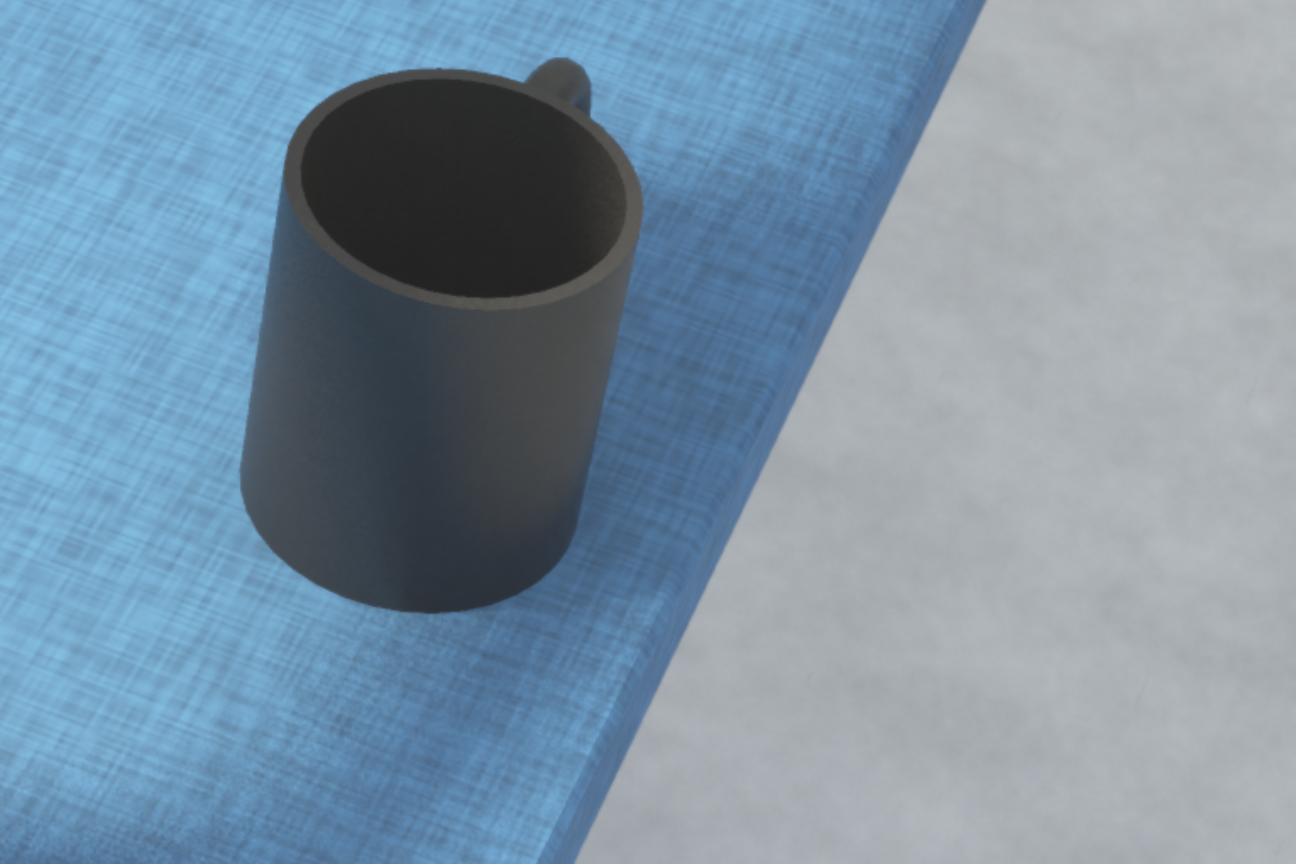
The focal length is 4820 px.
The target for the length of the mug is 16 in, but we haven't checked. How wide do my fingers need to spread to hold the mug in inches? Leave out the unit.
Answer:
2.5
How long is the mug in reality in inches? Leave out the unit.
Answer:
4
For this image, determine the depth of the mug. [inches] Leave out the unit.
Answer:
33.6
